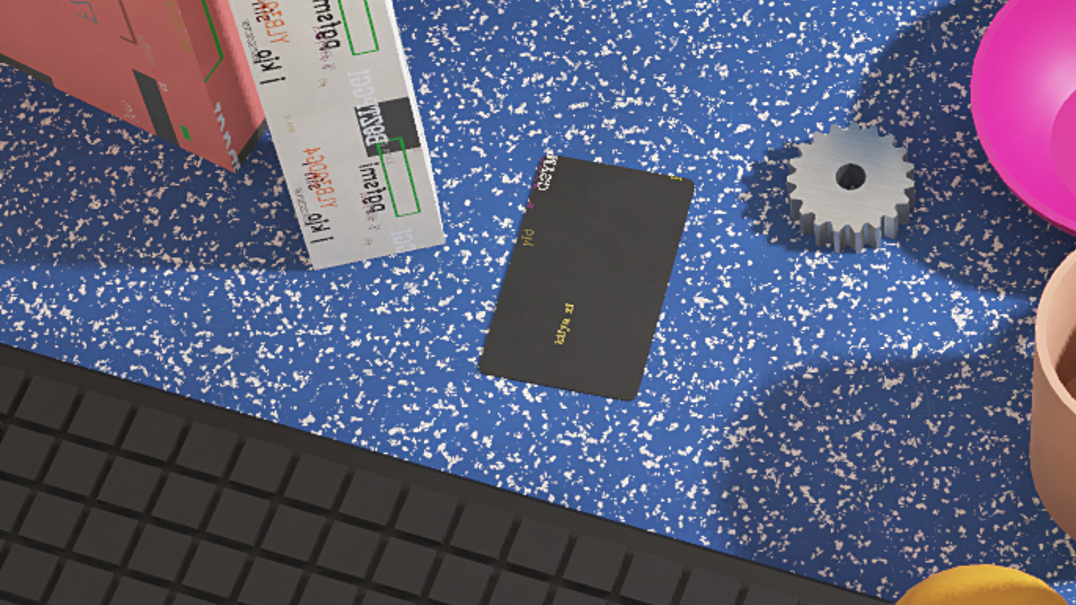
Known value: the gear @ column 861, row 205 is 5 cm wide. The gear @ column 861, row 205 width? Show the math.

Real span ≈ 5.0 cm (given)
So the width is 5.0 cm.
